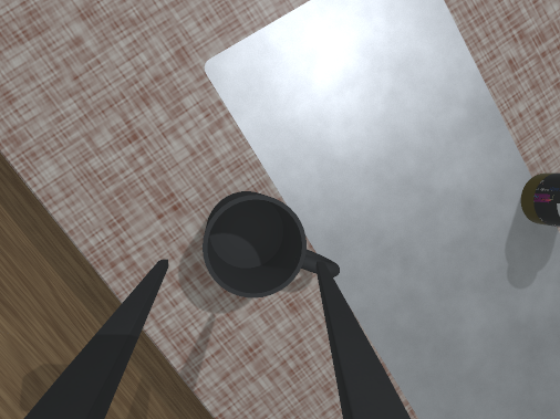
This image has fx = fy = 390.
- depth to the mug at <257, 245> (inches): 13
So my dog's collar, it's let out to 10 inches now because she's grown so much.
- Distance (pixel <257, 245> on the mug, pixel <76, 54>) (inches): 8
